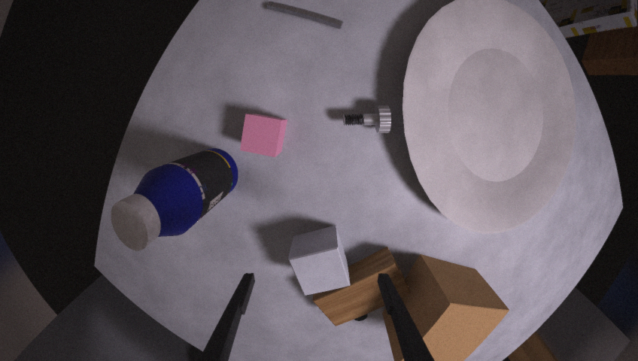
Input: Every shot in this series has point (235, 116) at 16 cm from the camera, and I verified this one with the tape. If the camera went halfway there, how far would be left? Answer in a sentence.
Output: That would be 8 cm.
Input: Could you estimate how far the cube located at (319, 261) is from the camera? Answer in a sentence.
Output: That's 15 cm.
